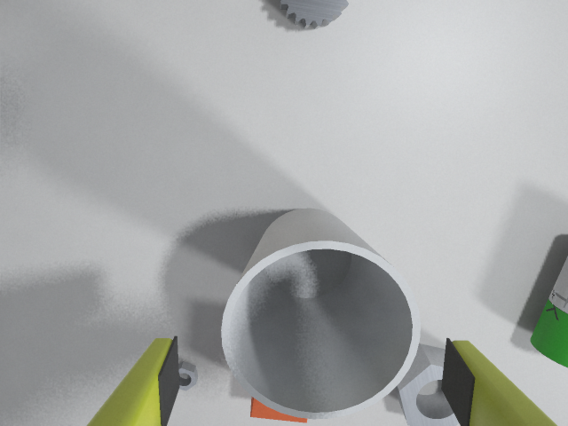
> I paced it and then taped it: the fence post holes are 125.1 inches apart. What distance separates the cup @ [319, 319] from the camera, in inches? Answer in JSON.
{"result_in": 9.6}
